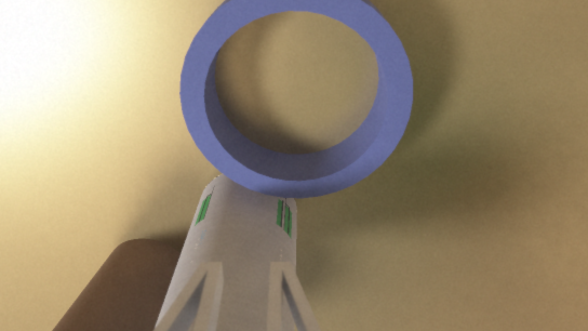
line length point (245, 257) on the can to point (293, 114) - 2.9 inches
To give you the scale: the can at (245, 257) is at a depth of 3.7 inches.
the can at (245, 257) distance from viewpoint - 3.7 inches
